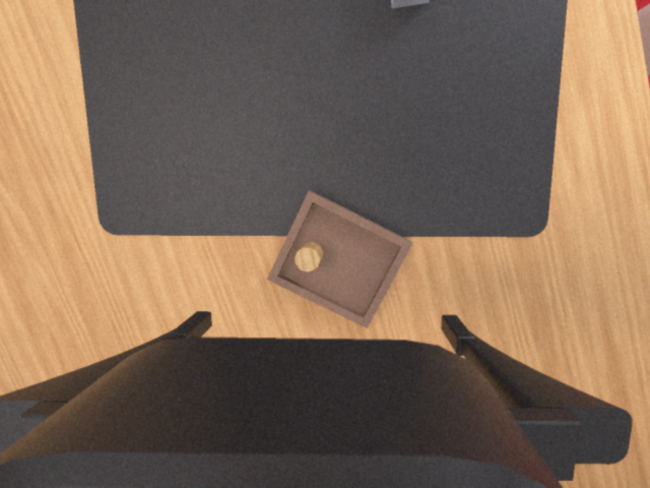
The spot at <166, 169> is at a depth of 30.4 centimetres.
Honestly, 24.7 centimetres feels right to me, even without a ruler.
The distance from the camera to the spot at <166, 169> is 30.4 centimetres.
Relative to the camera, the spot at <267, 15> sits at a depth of 27.6 centimetres.
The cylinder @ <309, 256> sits 27.6 centimetres from the camera.
